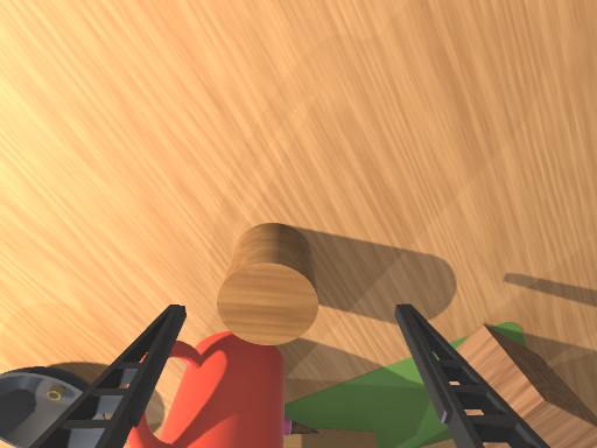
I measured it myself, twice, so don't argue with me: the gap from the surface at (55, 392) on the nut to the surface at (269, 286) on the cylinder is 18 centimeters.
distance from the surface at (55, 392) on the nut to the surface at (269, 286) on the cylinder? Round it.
It comes to 18 centimeters.
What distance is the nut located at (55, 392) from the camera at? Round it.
That's 20 centimeters.
